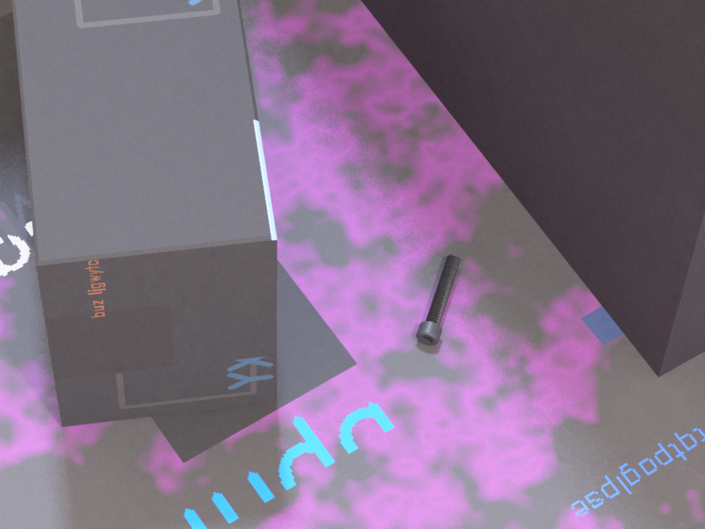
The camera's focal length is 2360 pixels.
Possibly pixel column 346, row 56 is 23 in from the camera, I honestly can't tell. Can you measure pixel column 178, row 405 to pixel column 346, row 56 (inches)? Approximately 4.9 in.
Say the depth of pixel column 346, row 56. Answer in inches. Approximately 26.6 in.
